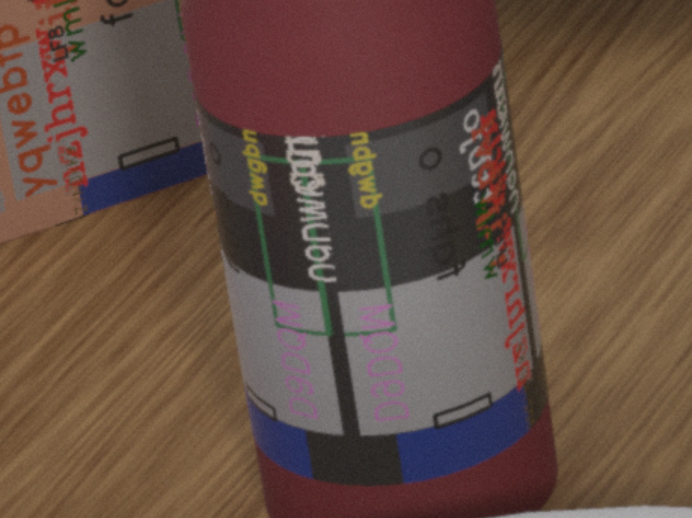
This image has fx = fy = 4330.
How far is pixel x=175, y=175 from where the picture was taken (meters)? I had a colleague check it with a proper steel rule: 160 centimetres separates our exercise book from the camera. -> 0.8
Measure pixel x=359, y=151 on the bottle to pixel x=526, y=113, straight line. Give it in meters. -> 0.168
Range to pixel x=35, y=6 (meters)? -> 0.773
